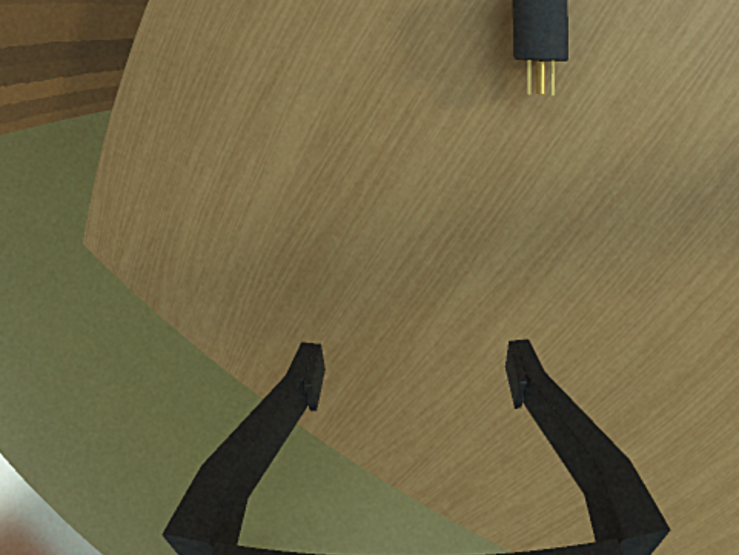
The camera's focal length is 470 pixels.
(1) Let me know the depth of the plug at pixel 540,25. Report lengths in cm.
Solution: Approximately 20 cm.
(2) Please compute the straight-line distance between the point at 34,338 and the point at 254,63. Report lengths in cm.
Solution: Roughly 230 cm in a straight line.
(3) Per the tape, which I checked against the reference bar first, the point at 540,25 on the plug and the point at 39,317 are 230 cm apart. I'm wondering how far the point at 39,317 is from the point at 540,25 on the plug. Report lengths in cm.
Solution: It comes to 230 cm.
